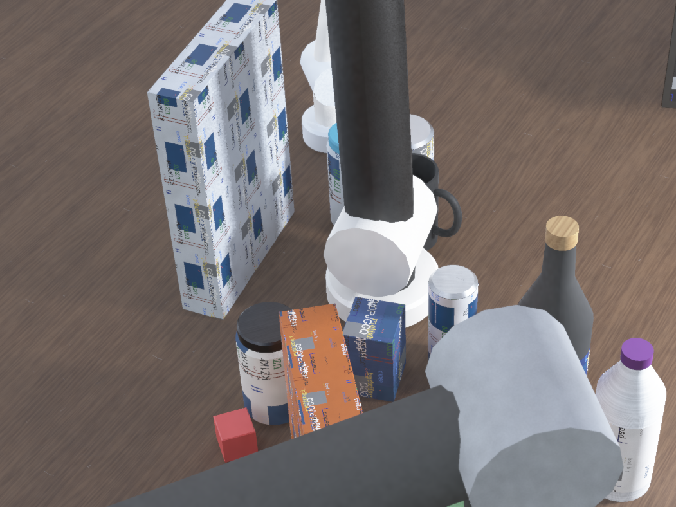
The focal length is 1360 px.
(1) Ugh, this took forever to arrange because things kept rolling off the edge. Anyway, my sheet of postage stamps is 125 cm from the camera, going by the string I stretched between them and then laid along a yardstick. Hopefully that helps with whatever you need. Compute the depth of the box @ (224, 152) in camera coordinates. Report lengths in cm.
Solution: ~150.5 cm.
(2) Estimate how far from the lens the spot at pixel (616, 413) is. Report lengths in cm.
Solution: ~131.3 cm.
